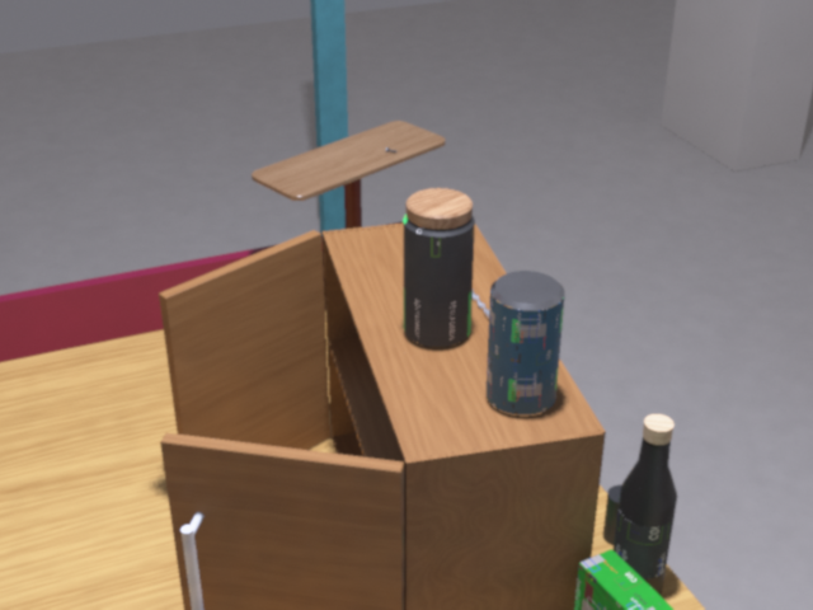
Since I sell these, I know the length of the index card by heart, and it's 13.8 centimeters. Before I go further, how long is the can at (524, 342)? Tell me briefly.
13.4 centimeters end to end.
